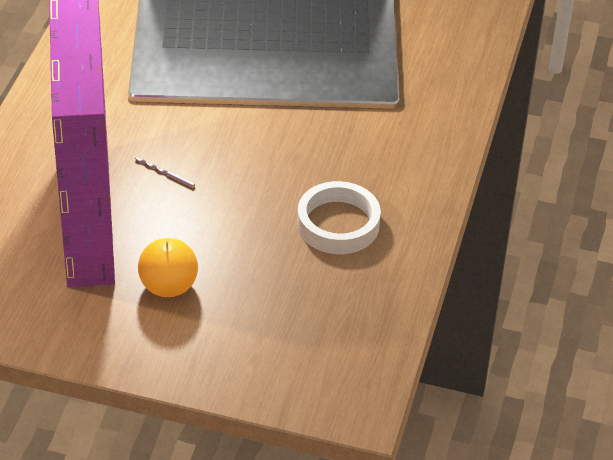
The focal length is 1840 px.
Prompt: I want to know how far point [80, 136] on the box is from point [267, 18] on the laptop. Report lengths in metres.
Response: 0.5

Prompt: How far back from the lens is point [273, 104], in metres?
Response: 2.3

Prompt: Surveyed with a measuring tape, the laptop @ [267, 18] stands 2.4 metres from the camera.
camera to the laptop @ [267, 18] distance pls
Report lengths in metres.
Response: 2.4

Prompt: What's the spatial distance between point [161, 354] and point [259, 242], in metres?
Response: 0.2

